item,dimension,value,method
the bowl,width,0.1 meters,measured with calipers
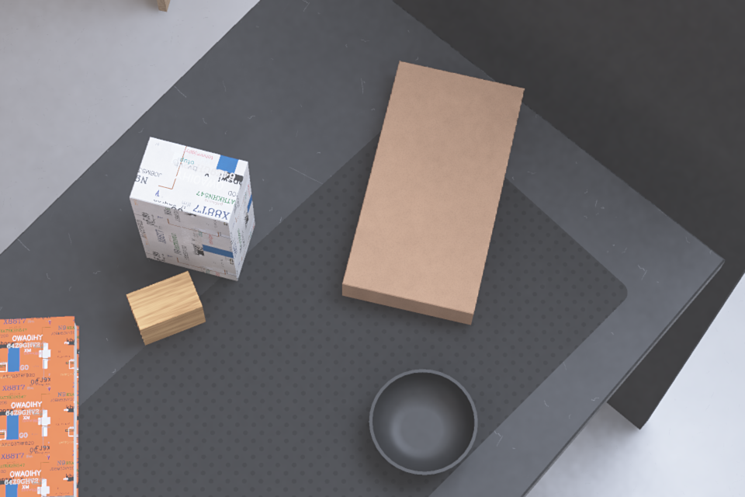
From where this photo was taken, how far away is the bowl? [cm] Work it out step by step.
True size ≈ 10.0 cm (your figure)
Endpoints: (375, 445), (470, 398)
Size in the image = √((470 − 375)² + (445 − 398)²) = 106 px
Focal length ≈ 1730 px
Distance = focal length × true size / size in the image = 1730 × 10.0 / 106 = 163.2 cm
